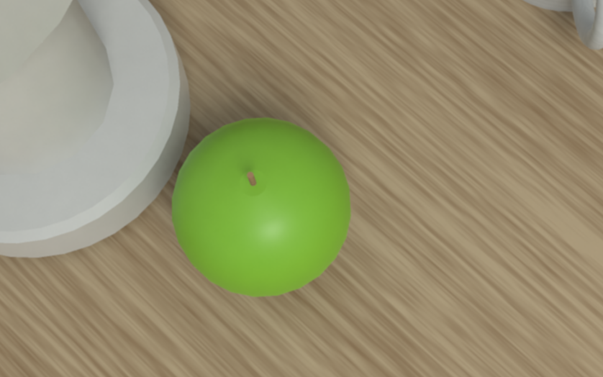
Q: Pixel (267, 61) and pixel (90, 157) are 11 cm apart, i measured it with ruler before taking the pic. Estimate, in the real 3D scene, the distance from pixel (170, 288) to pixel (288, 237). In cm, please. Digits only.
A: 9.4
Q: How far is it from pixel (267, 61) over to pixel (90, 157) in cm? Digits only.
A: 11
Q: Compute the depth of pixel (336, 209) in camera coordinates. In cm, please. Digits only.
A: 44.1
